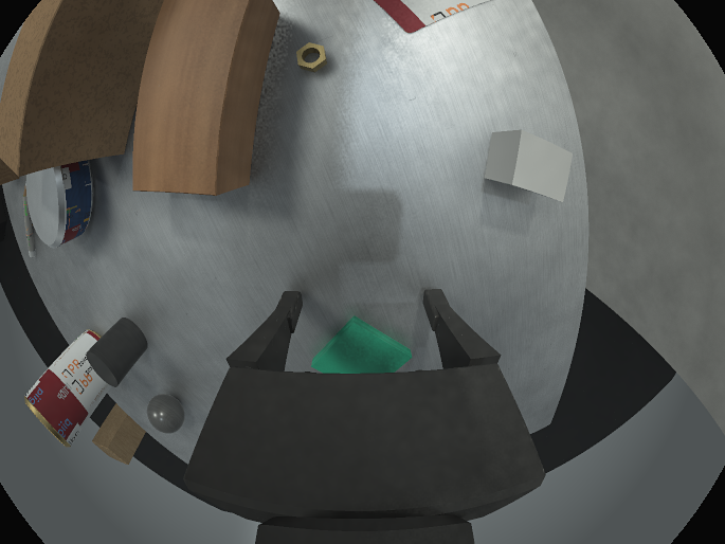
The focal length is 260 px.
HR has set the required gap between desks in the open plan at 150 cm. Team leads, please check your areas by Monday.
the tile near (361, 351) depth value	15.6 cm
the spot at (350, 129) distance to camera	11 cm
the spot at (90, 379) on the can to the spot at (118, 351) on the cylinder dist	8.1 cm
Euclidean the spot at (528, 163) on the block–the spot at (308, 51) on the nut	11.3 cm
